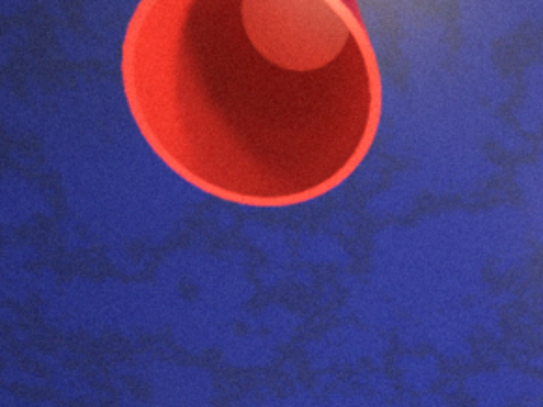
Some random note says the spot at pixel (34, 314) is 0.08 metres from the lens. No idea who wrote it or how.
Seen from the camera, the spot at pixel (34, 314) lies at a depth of 0.4 metres.
